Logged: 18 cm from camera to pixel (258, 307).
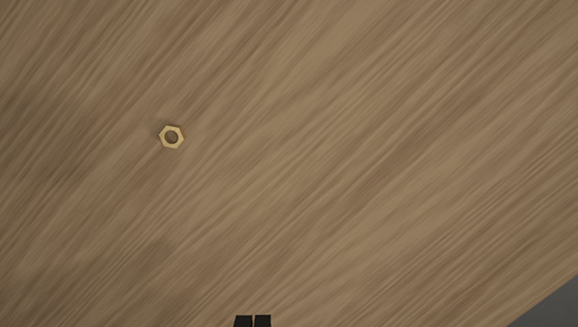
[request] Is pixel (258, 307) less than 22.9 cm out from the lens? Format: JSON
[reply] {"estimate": true}
